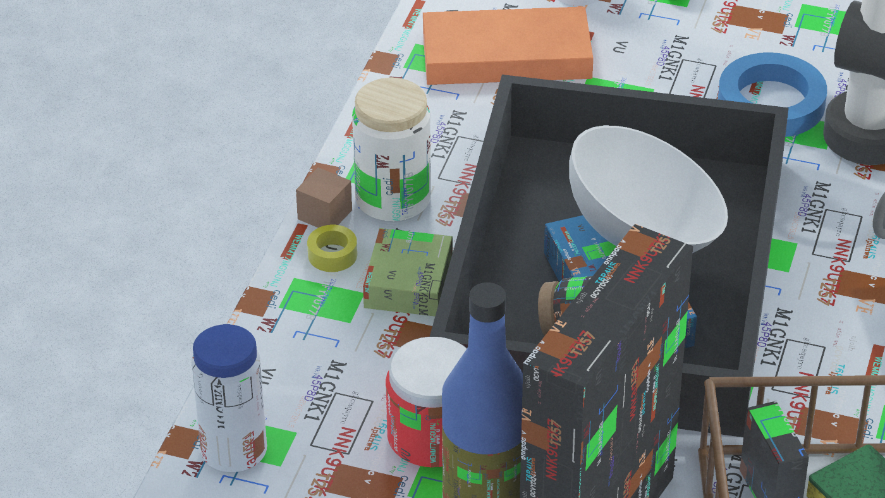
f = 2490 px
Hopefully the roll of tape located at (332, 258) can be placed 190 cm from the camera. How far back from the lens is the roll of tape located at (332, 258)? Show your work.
Actual size ≈ 4.9 cm
Edges: (307, 248), (356, 248)
Apparent size = 356 − 307 = 49 px
Depth = focal length × actual size ÷ apparent size = 2490 × 4.9 ÷ 49 = 249.0 cm
